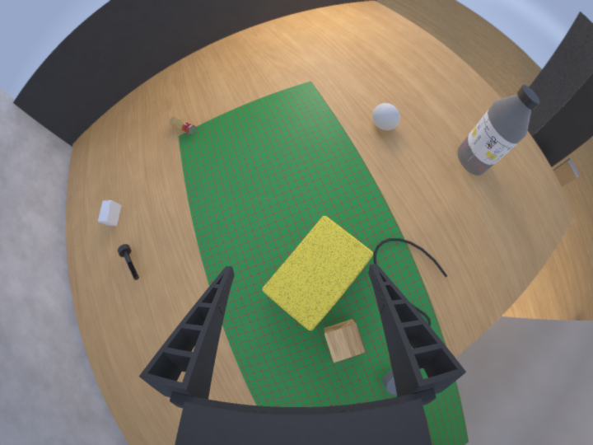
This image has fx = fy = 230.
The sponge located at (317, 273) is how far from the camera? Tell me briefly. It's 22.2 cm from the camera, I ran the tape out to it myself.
Along the camera's viewing axis, the sponge located at (317, 273) is 22.2 cm out.
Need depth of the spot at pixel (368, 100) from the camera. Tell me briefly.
The distance from the camera to the spot at pixel (368, 100) is 31.8 cm.
